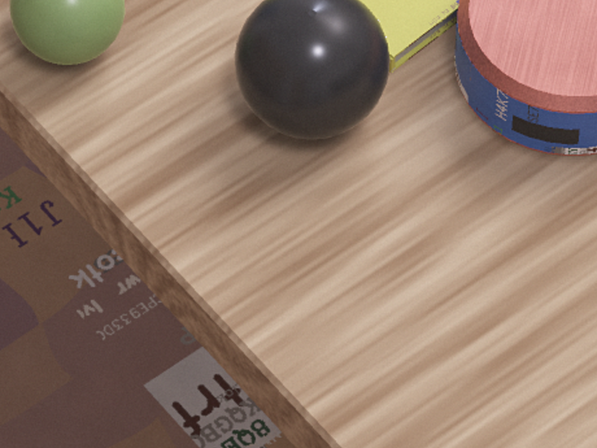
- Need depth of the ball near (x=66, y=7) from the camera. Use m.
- 1.25 metres
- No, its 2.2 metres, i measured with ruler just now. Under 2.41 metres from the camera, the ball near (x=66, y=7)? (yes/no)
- Yes
